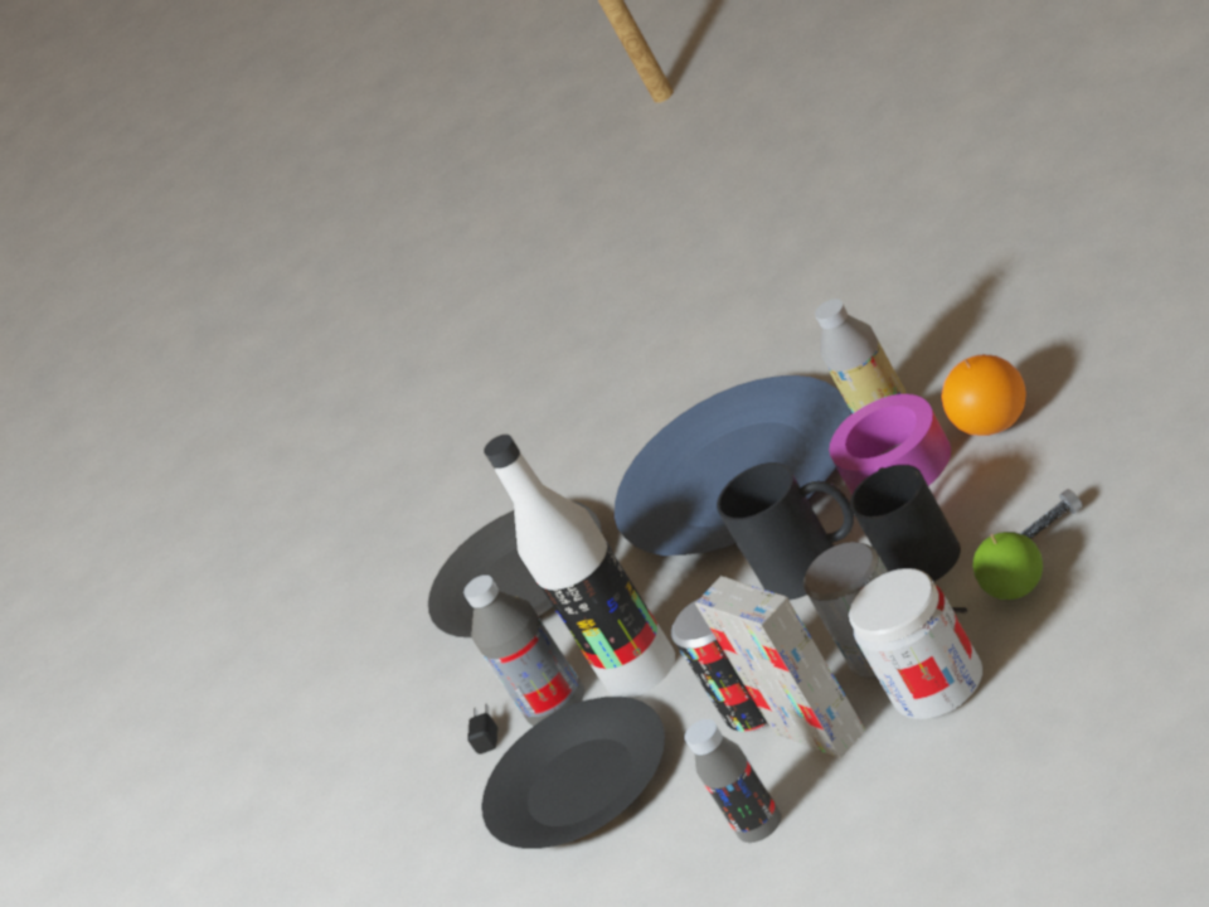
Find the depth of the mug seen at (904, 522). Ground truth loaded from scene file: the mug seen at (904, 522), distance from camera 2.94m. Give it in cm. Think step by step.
Depth ≈ 294.0 cm (from the question)
Answer: 294.0 cm
